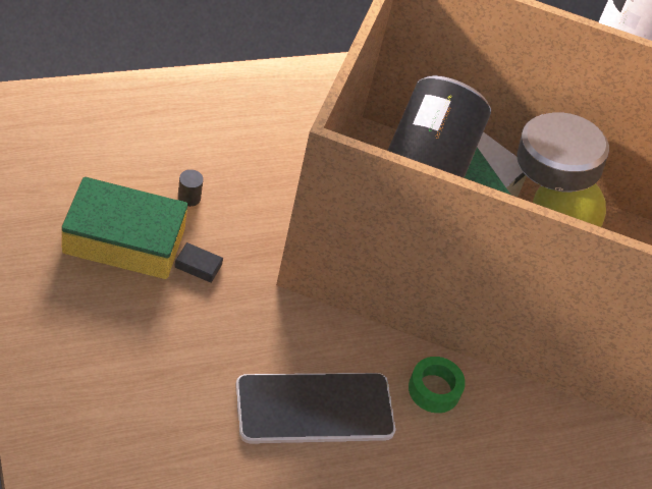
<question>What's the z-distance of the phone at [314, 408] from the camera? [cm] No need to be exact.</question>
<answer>112 cm</answer>
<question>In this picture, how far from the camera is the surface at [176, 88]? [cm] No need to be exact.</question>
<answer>135 cm</answer>
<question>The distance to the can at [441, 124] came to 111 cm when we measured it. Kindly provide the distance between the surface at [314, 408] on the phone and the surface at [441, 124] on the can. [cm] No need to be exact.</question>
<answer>28 cm</answer>
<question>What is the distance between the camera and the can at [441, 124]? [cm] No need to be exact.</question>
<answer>111 cm</answer>
